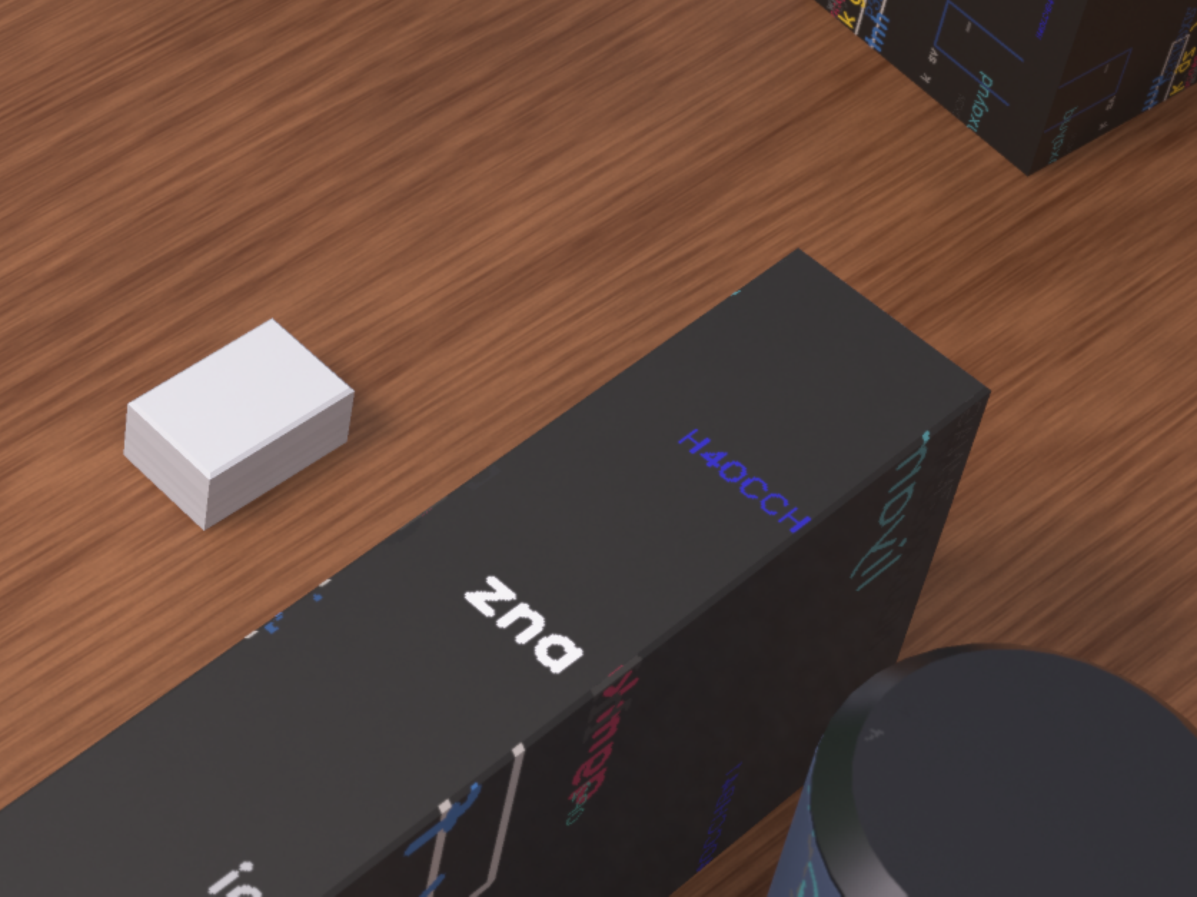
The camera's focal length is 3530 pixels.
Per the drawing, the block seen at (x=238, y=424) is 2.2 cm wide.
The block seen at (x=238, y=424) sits 53.1 cm from the camera.
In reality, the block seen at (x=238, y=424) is 2.2 cm wide.
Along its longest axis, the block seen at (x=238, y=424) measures 3.2 cm.
